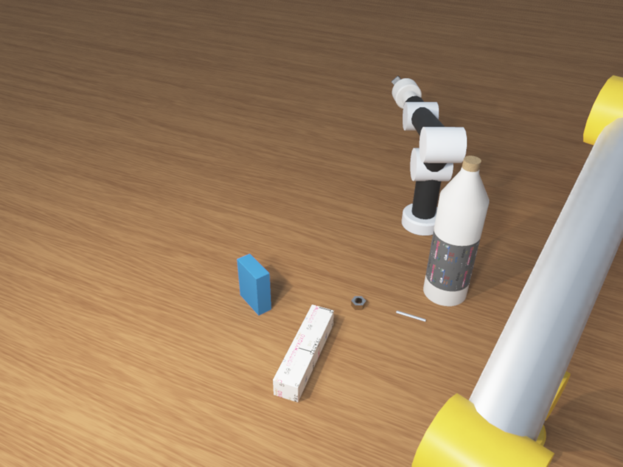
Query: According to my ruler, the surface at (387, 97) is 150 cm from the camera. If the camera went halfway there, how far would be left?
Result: 75 cm
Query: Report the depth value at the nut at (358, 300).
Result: 86.4 cm
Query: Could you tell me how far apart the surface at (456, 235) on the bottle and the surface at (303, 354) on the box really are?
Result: 27 cm
